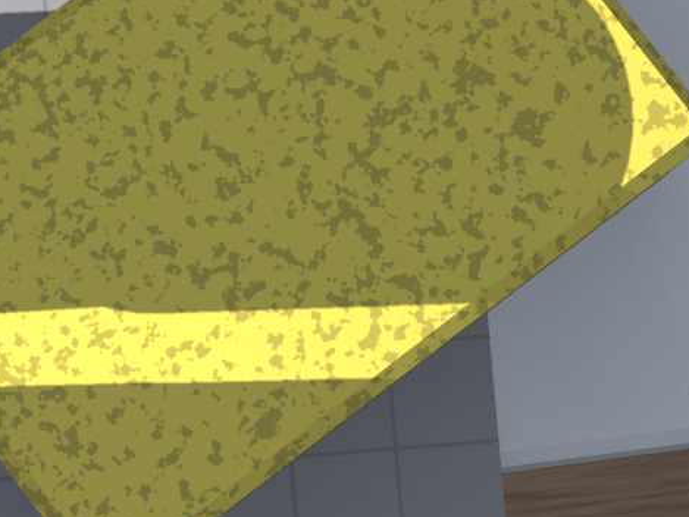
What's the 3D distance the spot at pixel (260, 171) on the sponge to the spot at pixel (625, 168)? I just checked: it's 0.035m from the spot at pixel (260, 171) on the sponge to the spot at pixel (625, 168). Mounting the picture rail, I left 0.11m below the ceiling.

0.035m

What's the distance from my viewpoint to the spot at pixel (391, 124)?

~0.298m

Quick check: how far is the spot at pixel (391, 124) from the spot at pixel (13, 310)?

~0.04m

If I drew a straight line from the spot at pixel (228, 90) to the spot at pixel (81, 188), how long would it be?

~0.017m

